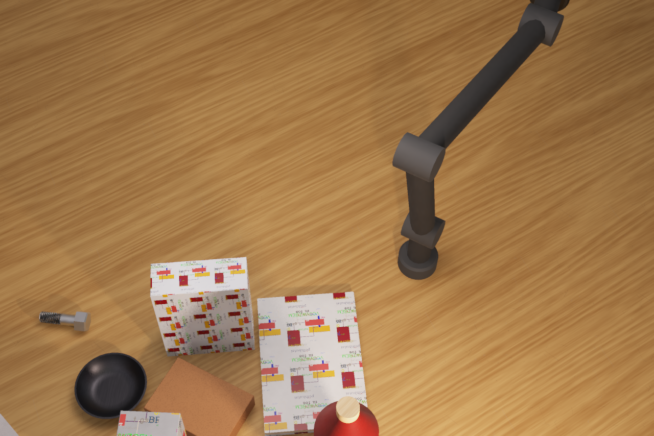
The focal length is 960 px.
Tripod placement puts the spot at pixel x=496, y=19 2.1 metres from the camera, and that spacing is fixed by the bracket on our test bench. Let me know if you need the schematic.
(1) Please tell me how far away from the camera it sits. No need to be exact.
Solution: 2.1 metres.
